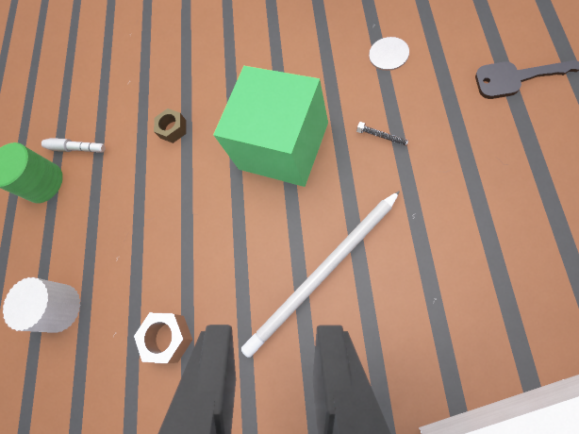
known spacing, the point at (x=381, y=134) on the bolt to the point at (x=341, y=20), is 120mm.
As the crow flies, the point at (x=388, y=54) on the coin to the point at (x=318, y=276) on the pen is 188mm.
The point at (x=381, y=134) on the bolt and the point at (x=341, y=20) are 120mm apart.
